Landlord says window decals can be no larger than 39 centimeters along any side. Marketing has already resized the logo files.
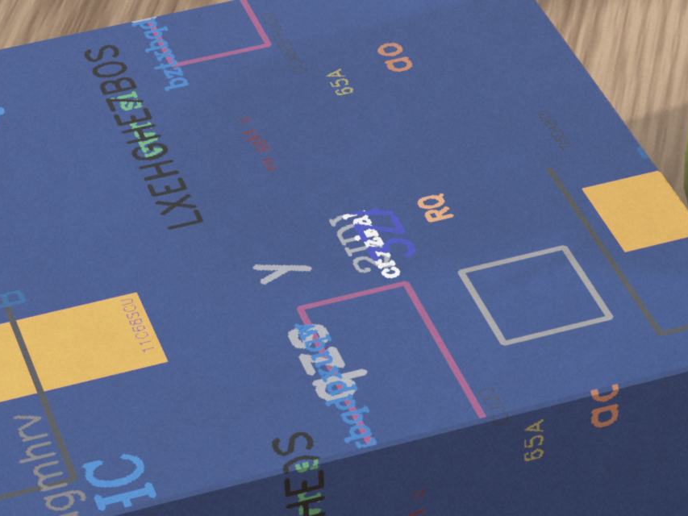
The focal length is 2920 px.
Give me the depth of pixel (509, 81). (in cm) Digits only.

72.6

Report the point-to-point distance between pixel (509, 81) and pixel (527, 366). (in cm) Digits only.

11

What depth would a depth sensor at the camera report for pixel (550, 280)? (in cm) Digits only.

66.3

